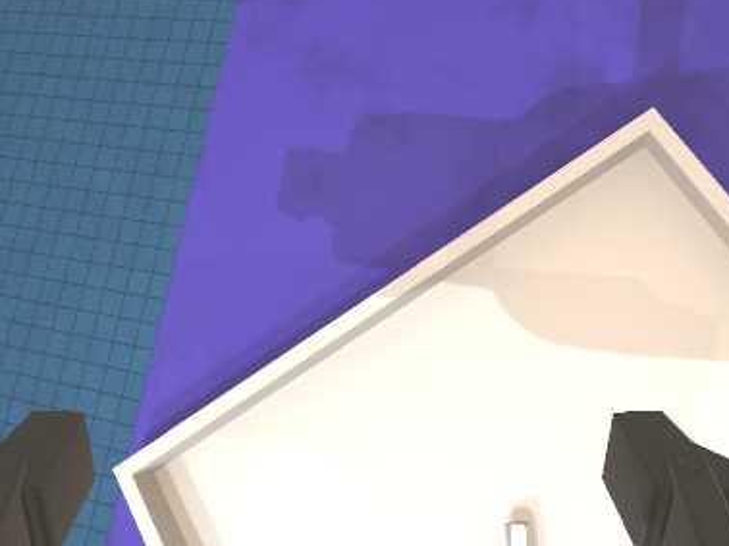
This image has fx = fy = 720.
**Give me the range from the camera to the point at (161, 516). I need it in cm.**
28.3 centimeters.

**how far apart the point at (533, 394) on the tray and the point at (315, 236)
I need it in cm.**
10.9 centimeters.

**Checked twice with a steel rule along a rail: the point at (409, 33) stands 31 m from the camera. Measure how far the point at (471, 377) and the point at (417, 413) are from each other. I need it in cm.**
2.5 centimeters.

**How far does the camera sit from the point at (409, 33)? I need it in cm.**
Roughly 31 centimeters. The 31 m figure must have the wrong number or unit.

